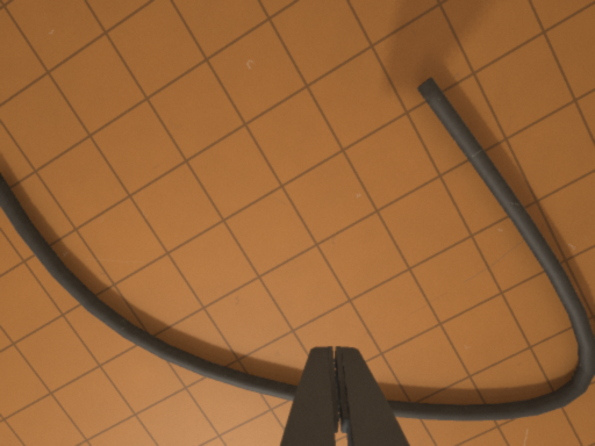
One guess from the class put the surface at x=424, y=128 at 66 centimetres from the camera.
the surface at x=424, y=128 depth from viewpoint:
15 centimetres
